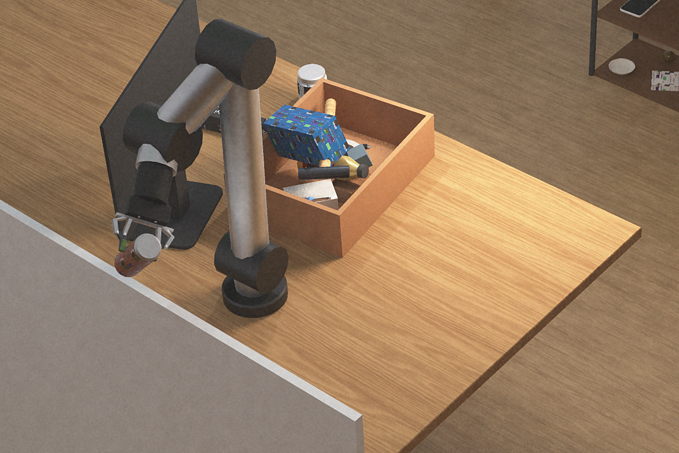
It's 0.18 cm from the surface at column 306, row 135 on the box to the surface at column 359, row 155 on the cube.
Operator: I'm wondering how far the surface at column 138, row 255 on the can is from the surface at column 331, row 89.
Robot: about 0.98 m
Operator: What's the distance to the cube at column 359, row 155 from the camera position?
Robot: about 3.96 m
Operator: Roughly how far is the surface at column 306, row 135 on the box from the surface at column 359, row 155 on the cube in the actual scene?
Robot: That 0.18 cm doesn't fit this picture. I'd estimate 0.18 m.
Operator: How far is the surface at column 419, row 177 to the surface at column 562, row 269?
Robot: about 0.44 m
